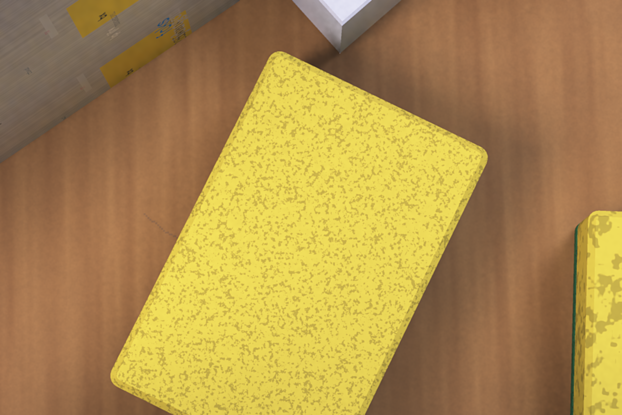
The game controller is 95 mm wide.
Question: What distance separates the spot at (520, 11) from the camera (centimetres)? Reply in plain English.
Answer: The camera sees the spot at (520, 11) at a depth of 57.9 centimeters.

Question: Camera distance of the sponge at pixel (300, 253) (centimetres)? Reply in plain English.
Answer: The camera sees the sponge at pixel (300, 253) at a depth of 52.9 centimeters.

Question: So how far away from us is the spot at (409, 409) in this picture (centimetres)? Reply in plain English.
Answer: The depth of the spot at (409, 409) is 56.3 centimeters.

